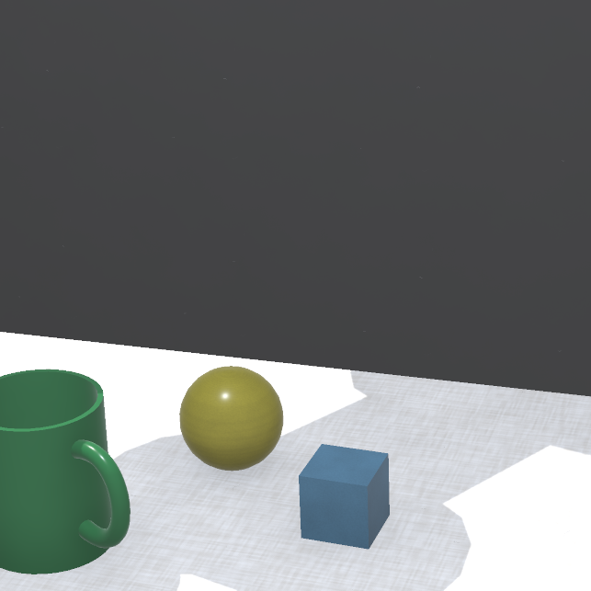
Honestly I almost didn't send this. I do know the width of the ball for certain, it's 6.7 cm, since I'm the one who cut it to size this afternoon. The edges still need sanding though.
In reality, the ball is 6.7 cm wide.
